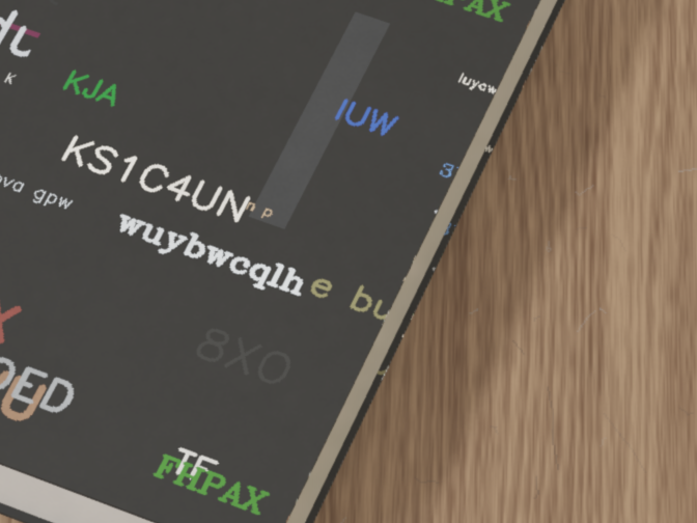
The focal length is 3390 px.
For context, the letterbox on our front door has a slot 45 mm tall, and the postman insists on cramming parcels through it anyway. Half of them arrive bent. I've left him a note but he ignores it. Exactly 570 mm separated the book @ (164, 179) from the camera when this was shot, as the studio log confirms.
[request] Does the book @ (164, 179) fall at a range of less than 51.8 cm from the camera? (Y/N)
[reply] N
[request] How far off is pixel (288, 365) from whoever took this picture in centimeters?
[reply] about 55 cm
